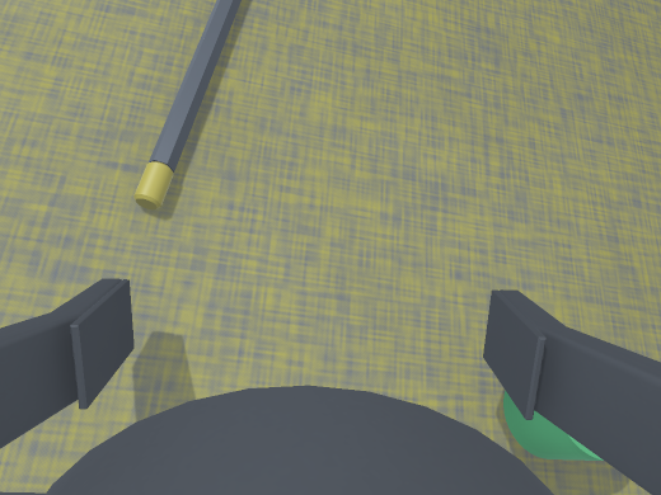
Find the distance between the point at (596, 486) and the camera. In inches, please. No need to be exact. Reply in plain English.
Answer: Relative to the camera, the point at (596, 486) sits at a depth of 7 inches.
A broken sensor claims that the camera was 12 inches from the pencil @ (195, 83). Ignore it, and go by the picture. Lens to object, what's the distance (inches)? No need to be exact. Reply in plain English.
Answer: Seen from the camera, the pencil @ (195, 83) lies at a depth of 7 inches.
